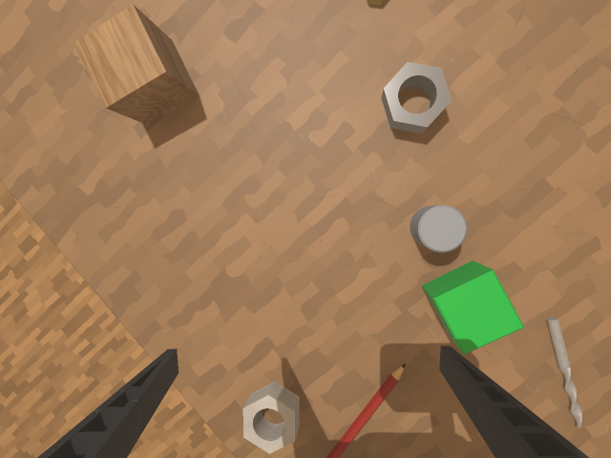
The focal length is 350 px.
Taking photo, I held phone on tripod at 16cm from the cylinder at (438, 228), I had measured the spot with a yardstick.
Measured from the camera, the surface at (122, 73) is 16.7cm away.
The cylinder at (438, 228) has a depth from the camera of 16cm.
